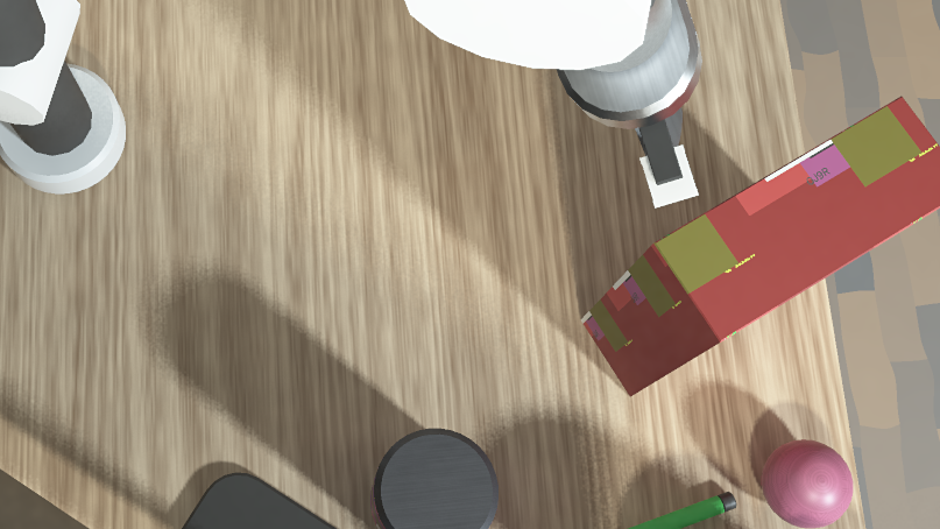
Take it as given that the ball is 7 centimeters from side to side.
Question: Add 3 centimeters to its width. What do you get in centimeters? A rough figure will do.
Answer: 10 centimeters.

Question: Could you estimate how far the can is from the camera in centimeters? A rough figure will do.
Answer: 95 centimeters.

